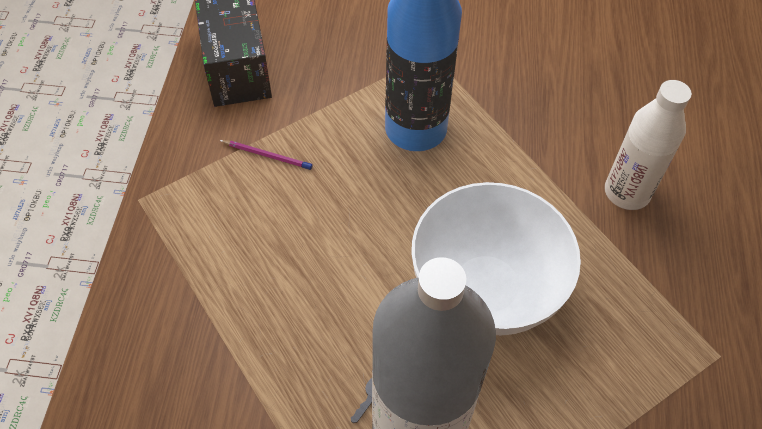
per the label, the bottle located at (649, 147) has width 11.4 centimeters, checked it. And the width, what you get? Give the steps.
Actual size = 11.4 cm (given)
Answer: 11.4 cm
